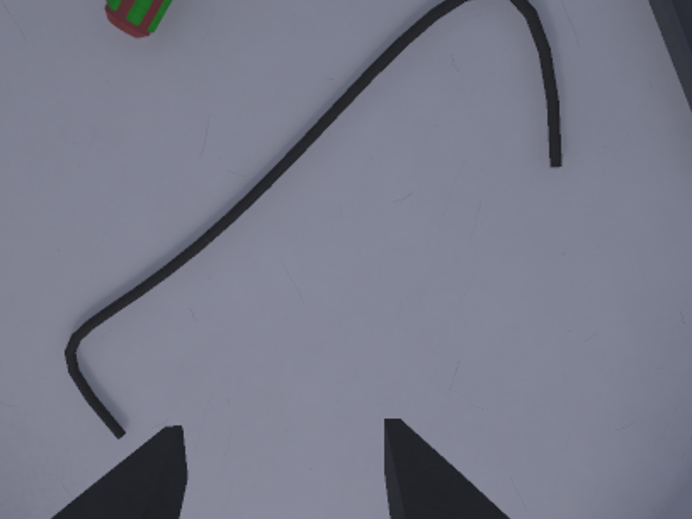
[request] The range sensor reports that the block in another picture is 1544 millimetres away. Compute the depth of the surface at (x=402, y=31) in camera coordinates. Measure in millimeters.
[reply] about 282 millimetres
